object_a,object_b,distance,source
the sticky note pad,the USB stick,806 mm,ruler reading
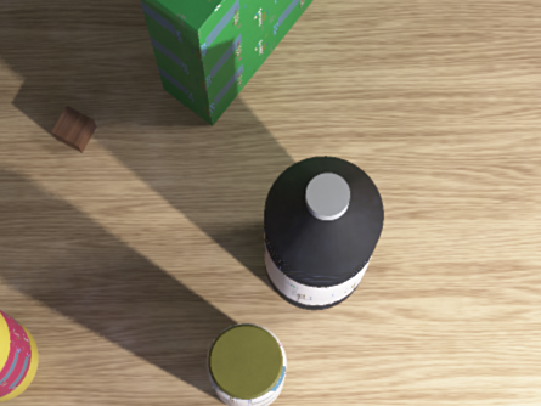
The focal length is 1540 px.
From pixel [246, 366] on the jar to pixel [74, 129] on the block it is 291 mm.
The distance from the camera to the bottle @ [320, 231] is 1081 mm.
